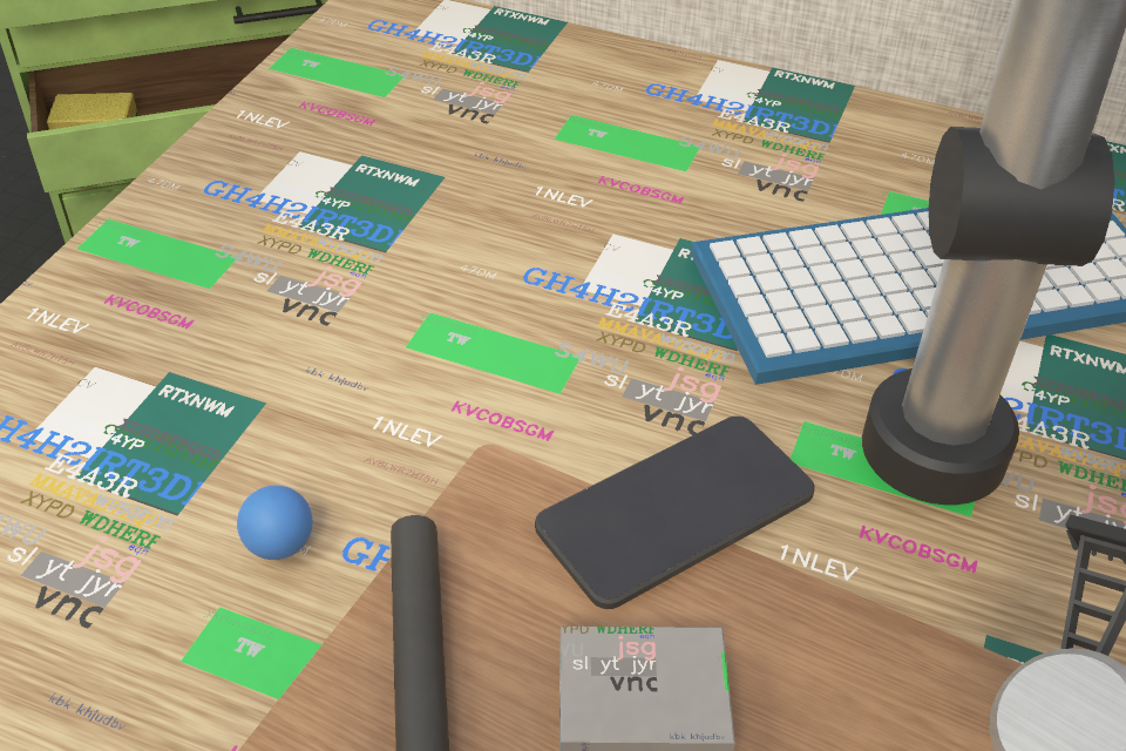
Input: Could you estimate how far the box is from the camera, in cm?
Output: 61.5
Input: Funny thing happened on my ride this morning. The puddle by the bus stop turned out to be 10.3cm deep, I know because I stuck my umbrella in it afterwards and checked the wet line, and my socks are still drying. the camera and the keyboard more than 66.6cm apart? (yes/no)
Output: yes
